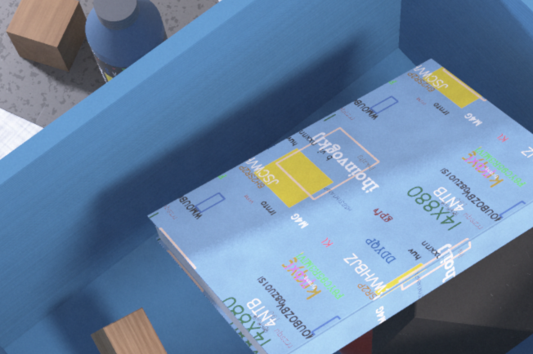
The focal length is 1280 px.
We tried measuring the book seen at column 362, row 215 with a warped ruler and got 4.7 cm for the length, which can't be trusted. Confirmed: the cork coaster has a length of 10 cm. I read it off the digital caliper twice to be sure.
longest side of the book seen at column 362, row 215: 21.6 cm
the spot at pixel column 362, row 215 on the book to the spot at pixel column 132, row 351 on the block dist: 21 cm
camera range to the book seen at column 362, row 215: 74.5 cm
